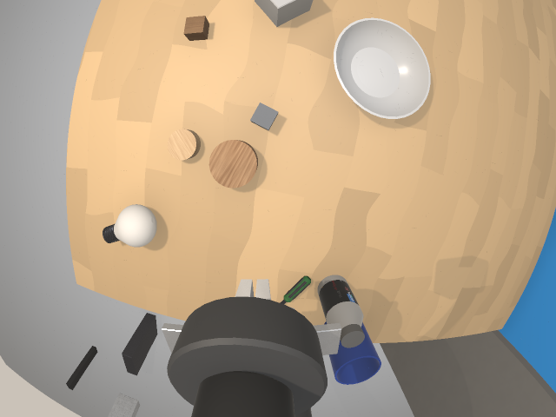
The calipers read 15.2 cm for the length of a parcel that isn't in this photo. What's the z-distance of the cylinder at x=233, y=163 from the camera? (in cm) 28.7 cm.
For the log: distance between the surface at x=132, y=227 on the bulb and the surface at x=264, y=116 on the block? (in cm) 21.4 cm.
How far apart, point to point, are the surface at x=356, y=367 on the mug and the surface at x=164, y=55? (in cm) 55.5 cm.
